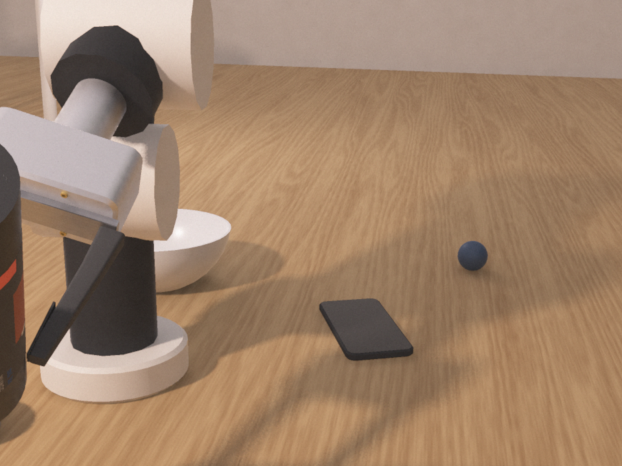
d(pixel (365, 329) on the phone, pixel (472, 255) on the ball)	0.254 meters
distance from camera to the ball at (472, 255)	1.118 meters
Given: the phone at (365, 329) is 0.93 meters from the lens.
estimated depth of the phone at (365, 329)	0.93 meters
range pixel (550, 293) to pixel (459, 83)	2.093 meters
